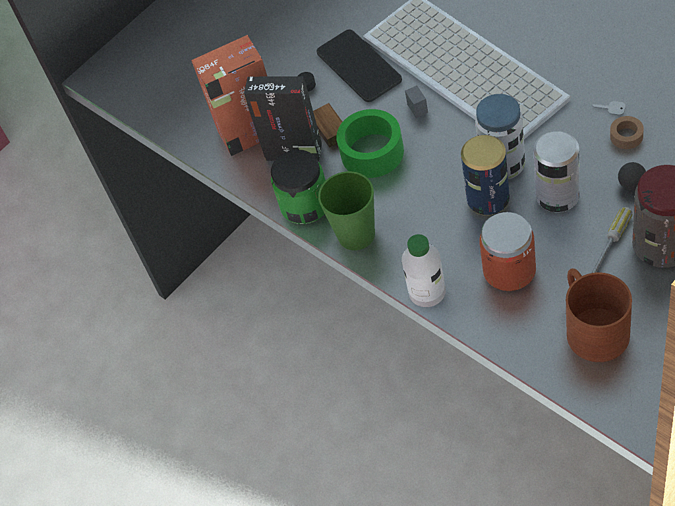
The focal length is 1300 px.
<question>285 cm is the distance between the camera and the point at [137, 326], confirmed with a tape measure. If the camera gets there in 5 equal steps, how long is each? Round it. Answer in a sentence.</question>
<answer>That would be 57 cm.</answer>
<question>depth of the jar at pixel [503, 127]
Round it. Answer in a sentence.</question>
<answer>The distance from the camera to the jar at pixel [503, 127] is 192 cm.</answer>
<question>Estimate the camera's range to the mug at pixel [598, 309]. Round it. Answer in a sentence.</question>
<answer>The distance from the camera to the mug at pixel [598, 309] is 186 cm.</answer>
